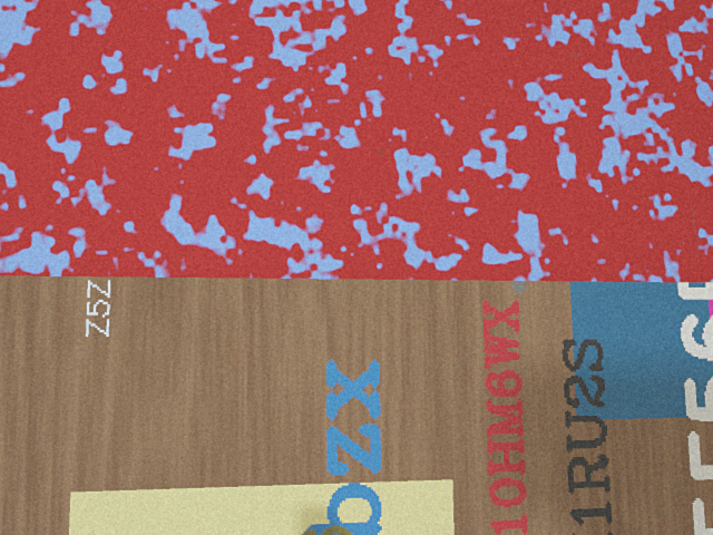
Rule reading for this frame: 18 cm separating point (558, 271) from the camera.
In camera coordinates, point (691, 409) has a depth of 18 cm.
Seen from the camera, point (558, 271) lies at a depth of 18 cm.
